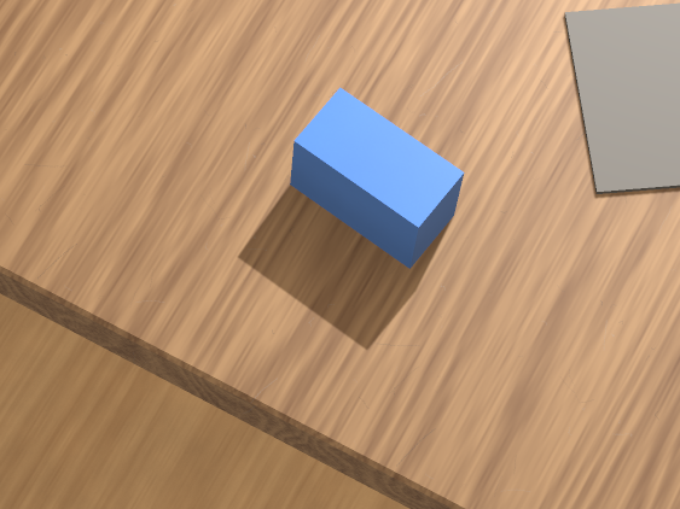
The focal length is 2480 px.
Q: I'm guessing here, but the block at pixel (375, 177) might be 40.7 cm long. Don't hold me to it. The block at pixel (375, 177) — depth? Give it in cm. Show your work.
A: Physical size ≈ 7.5 cm
Edge pixels: (305, 128), (445, 226)
Size in the image = sqrt((445 - 305)^2 + (226 - 128)^2) = 171 px
Depth = focal length * physical size / size in the image = 2480 * 7.5 / 171 = 108.8 cm
